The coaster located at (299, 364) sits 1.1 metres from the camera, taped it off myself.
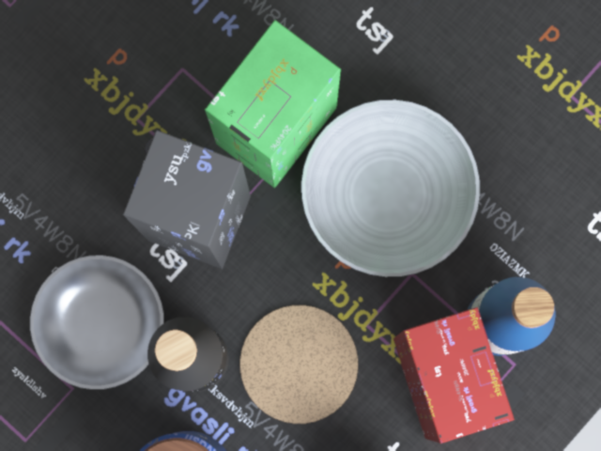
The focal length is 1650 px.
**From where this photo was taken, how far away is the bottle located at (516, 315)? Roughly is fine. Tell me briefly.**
0.9 metres from the camera.

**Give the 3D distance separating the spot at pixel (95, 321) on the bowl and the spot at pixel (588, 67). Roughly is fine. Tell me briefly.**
0.4 metres

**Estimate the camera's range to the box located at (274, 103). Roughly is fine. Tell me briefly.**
The camera is 1 metre from the box located at (274, 103).

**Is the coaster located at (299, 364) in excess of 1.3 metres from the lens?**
No

